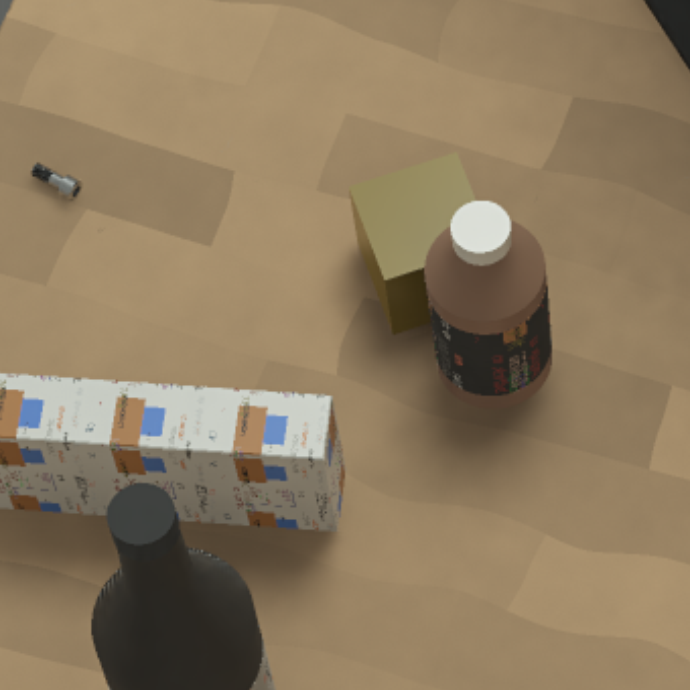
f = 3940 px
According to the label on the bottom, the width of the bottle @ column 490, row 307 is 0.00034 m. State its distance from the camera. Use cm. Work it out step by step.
0.00034 m can't be right, so I'll go by the picture.
True size ≈ 5.9 cm
Edges: (431, 311), (546, 298)
Size in the image = √((546 − 431)² + (311 − 298)²) = 116 px
Distance from the camera = focal length × true size / size in the image = 3940 × 5.9 / 116 = 200.4 cm
